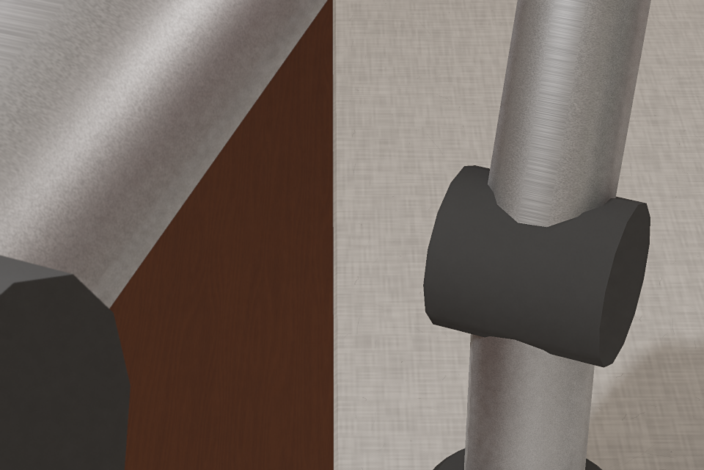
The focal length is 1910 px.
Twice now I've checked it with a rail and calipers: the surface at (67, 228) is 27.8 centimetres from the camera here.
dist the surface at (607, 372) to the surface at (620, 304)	21.7 centimetres
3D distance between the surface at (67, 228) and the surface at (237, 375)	186 centimetres
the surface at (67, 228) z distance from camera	27.8 centimetres
